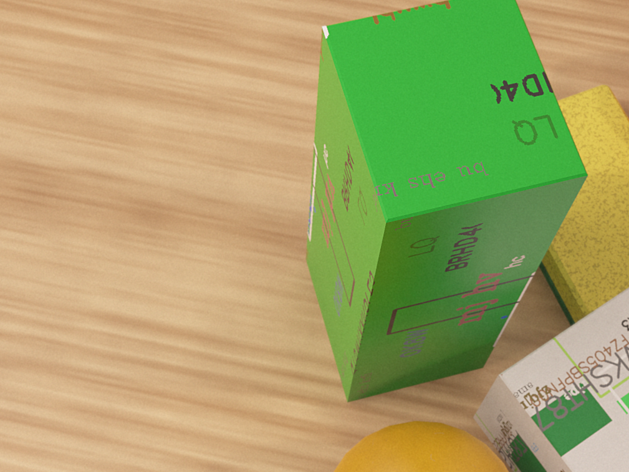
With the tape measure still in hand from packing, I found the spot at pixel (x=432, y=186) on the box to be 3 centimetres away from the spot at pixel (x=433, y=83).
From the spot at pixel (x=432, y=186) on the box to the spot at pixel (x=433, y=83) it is 3 centimetres.
